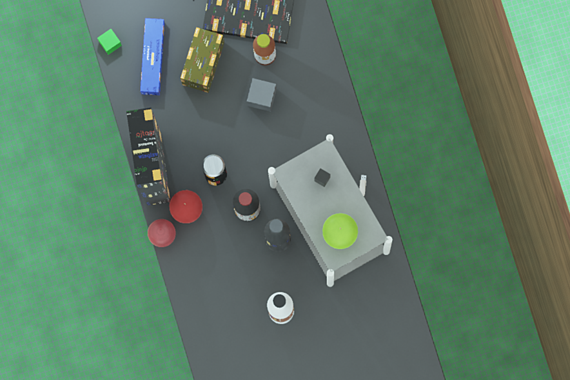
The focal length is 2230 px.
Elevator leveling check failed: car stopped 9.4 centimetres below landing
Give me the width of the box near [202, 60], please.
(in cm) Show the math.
Depth ≈ 530.6 cm
Opposite edges: (187, 55), (217, 64)
Apparent span = √((217 - 187)² + (64 - 55)²) = 31 px
Physical span = depth × apparent span / focal length = 530.6 × 31 / 2230 = 7.4 cm
